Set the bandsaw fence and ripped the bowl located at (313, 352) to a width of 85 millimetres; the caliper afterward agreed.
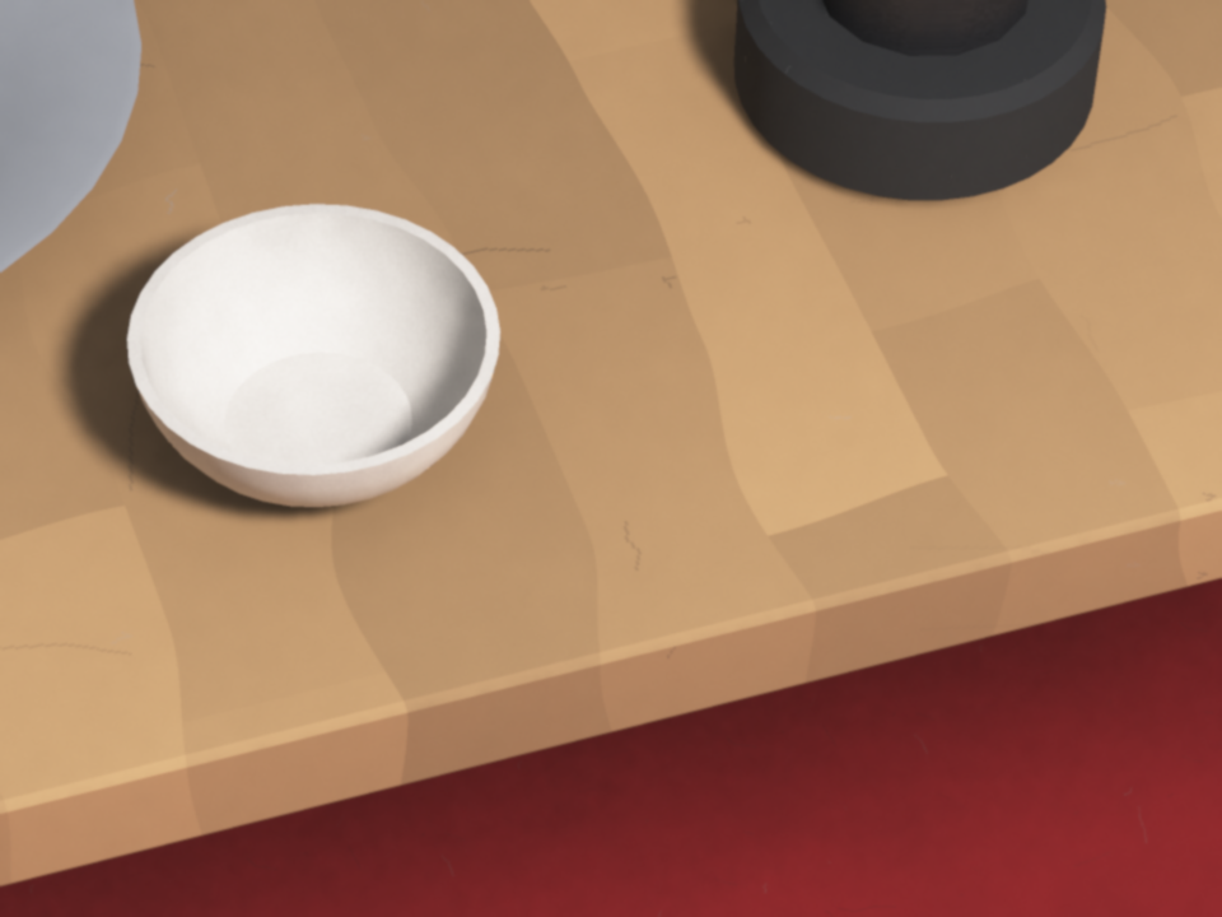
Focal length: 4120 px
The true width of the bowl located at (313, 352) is 85 millimetres.
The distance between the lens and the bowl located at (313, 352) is 995 millimetres.
